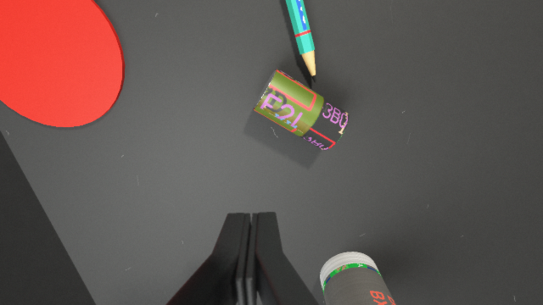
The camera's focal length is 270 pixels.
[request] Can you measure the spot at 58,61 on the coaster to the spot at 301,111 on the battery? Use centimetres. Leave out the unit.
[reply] 17.5
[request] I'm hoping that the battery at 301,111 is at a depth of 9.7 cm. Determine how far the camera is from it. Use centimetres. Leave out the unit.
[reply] 18.1
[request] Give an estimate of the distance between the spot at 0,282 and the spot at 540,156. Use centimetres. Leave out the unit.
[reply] 203
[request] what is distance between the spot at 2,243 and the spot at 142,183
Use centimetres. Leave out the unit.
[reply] 158.1
